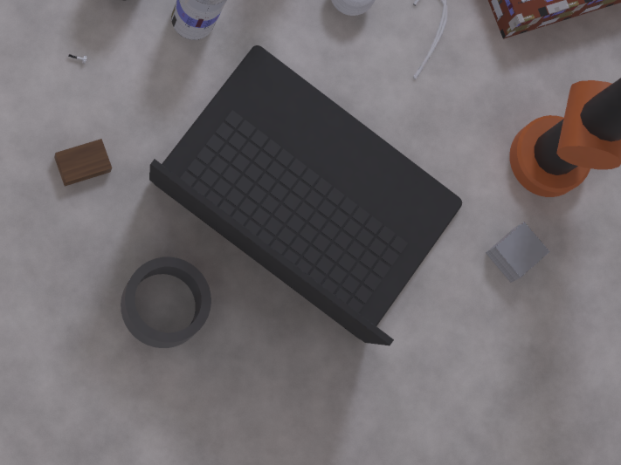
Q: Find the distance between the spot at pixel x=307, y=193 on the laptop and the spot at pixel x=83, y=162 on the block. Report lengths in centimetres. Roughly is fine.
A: 27
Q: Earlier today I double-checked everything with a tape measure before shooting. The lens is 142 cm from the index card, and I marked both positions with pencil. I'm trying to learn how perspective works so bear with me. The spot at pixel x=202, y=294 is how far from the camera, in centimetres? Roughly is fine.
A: 184
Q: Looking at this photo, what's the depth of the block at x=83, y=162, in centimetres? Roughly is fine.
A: 187
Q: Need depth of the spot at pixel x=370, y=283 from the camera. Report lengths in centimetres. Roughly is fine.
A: 193
